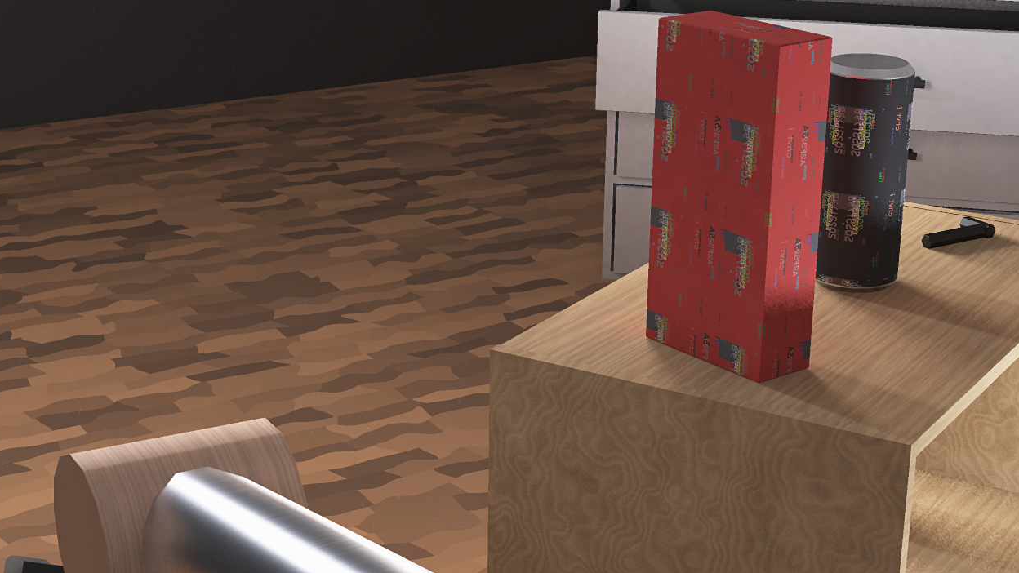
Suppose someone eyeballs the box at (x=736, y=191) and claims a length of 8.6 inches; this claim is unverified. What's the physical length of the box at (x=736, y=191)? ~7.2 inches.
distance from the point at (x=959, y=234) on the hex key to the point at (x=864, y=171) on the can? ~6 inches.
